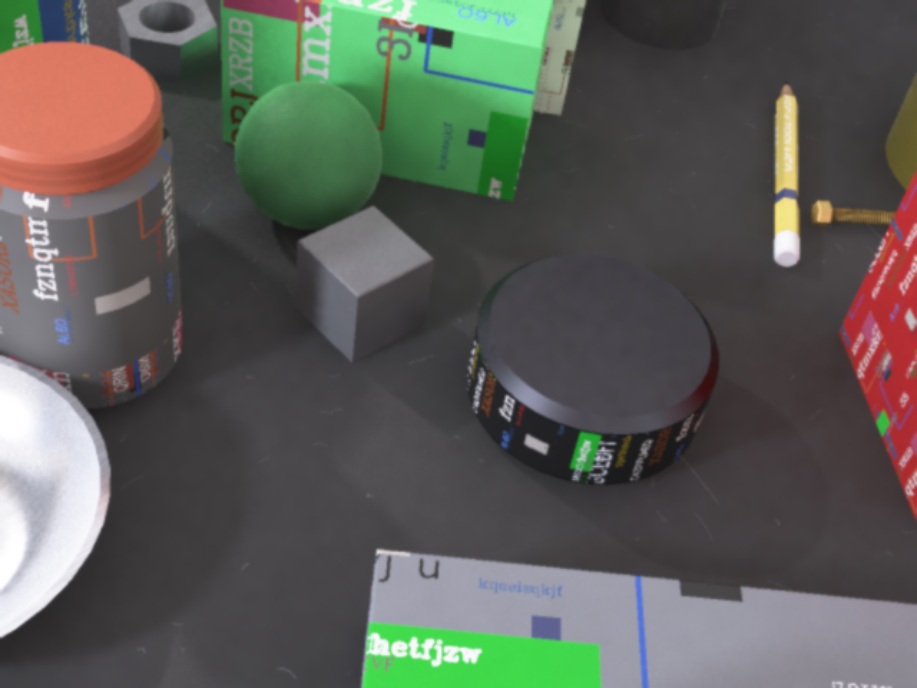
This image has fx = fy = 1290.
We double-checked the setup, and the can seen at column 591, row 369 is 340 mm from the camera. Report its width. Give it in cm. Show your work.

Depth = 34.0 cm (your figure)
Endpoints: (475, 330), (705, 407)
Span in the image = √((705 - 475)² + (407 - 330)²) = 243 px
Actual span = depth · span in the image / focal length = 34.0 · 243 / 1290 = 6.4 cm
